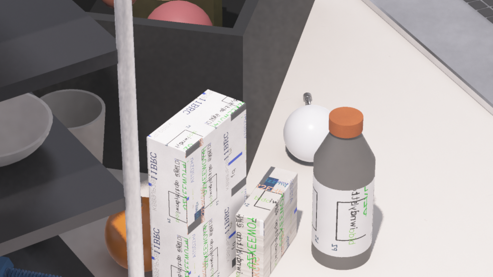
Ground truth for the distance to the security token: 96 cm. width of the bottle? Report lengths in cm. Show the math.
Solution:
Depth ≈ 141.7 cm
Opposite edges: (312, 187), (374, 189)
Apparent span = √((374 - 312)² + (189 - 187)²) = 62 px
Focal length ≈ 1600 px
Physical span = depth · apparent span / focal length = 141.7 · 62 / 1600 = 5.5 cm
